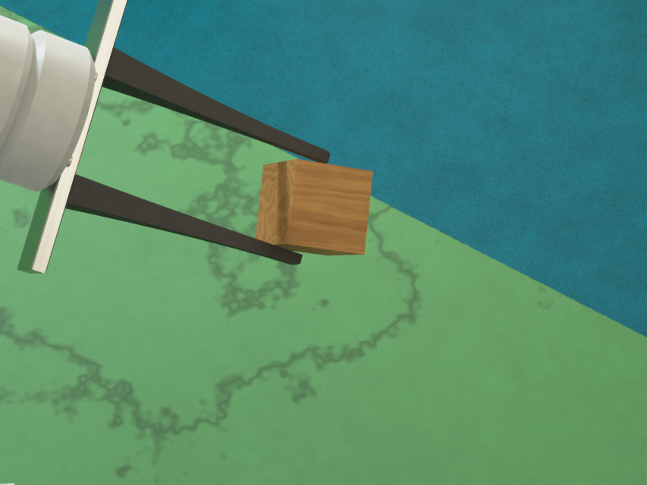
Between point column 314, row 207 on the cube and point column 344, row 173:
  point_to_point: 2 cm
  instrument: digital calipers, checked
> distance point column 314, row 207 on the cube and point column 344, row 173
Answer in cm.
2 cm
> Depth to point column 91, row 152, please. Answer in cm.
87 cm
